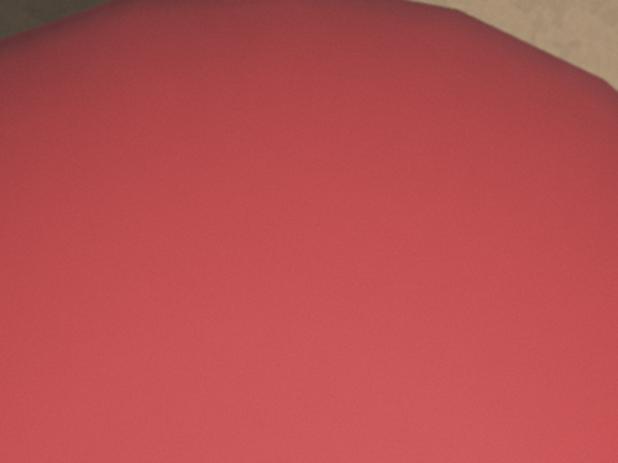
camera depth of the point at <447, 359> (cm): 25.6
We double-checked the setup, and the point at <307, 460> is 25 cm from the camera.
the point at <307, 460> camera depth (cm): 25
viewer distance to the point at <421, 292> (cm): 25.4
